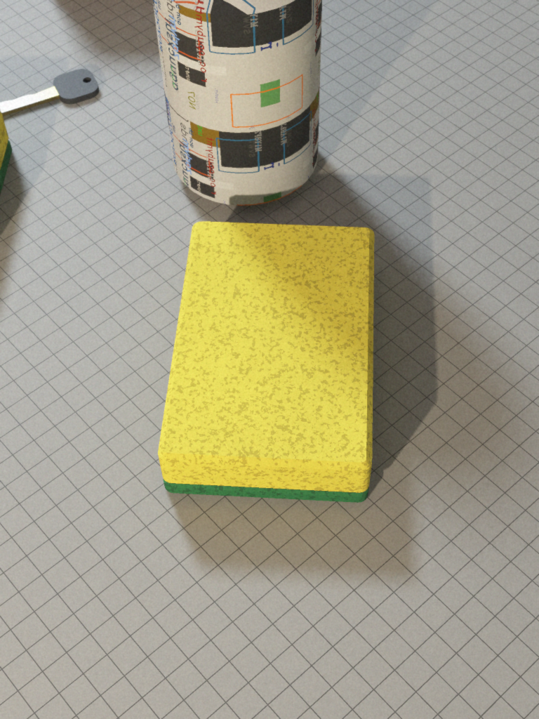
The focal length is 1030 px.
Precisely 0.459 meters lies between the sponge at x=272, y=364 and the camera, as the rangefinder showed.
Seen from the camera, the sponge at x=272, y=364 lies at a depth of 0.459 meters.
